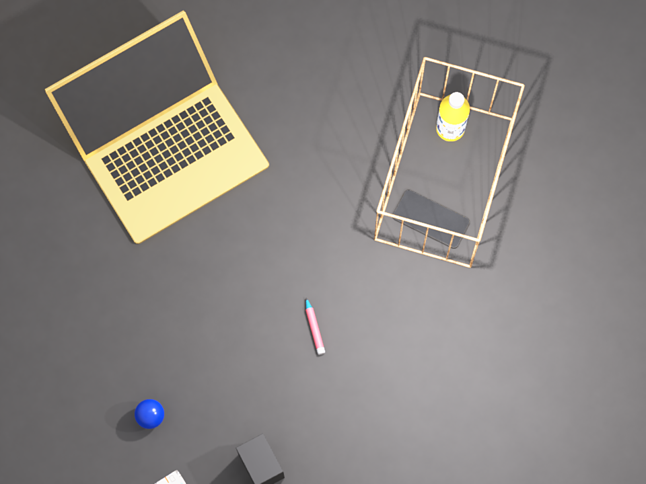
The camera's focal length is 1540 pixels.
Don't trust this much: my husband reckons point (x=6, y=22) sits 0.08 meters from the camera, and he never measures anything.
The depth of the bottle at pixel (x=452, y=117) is 3.15 meters.
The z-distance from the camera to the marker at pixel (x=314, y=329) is 3.14 meters.
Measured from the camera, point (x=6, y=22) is 3.35 meters away.
